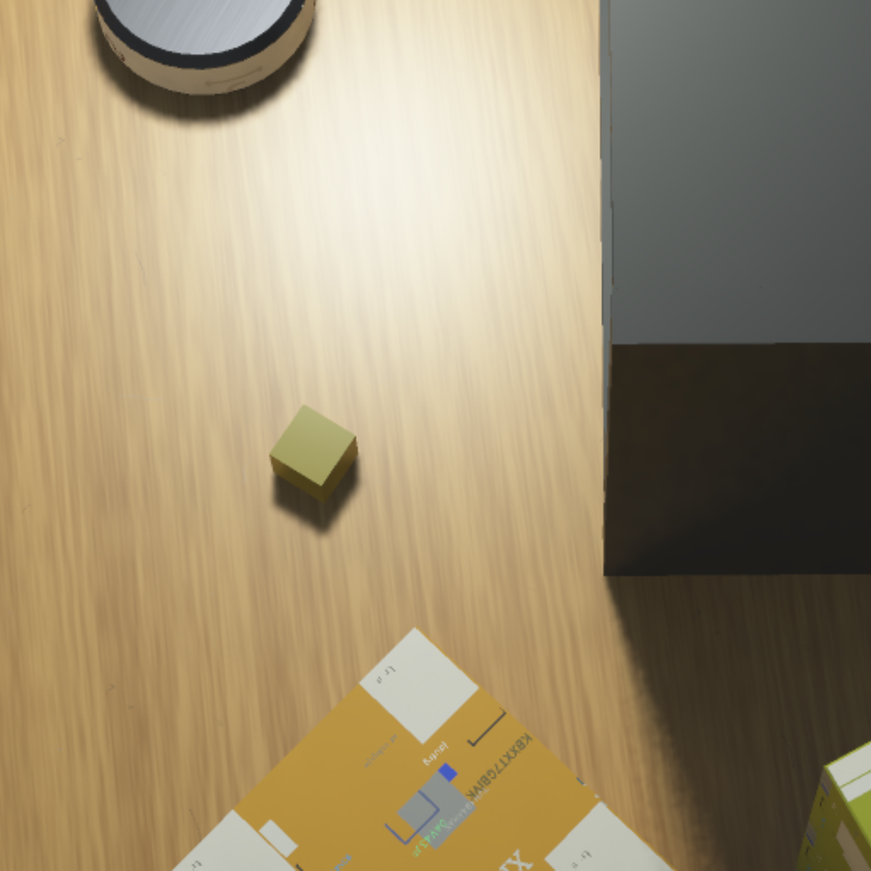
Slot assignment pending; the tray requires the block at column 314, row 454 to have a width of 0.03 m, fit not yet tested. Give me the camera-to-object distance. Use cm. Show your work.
Real size ≈ 2.6 cm
Edge pixels: (284, 433), (344, 473)
Size in the image = √((344 - 284)² + (473 - 433)²) = 72 px
Focal length ≈ 3960 px
Depth = focal length · real size / size in the image = 3960 · 2.6 / 72 = 143.0 cm
